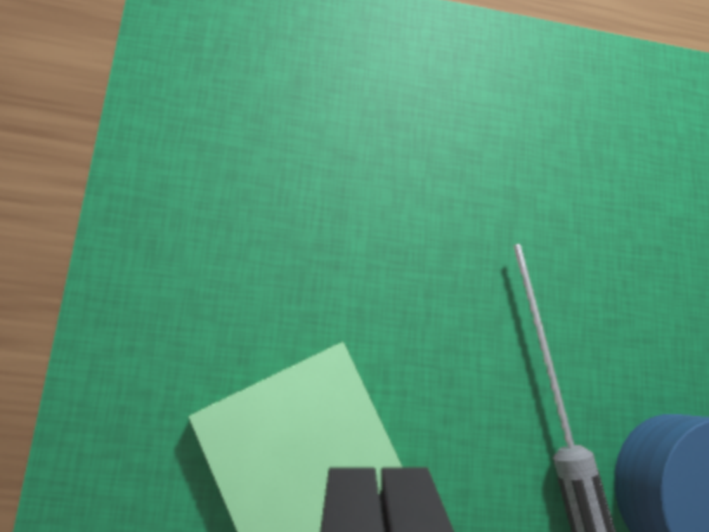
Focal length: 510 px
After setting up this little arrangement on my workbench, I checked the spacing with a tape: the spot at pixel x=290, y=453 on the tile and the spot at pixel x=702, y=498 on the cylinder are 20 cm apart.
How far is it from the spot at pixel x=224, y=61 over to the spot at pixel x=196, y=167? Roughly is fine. I get 7 cm.
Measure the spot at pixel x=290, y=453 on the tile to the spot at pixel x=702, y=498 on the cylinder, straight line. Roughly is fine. It's 20 cm.
